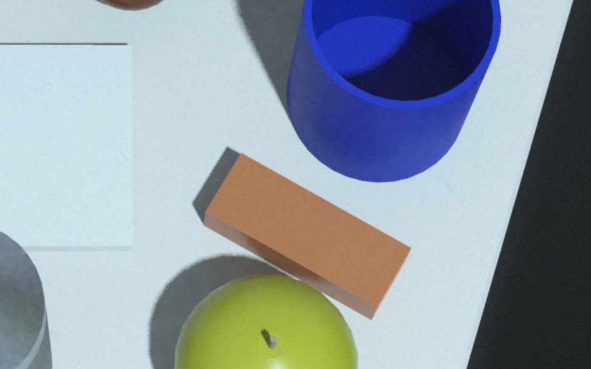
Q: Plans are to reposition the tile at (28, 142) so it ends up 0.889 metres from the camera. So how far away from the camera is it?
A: 0.865 metres
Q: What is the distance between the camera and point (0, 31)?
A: 0.886 metres
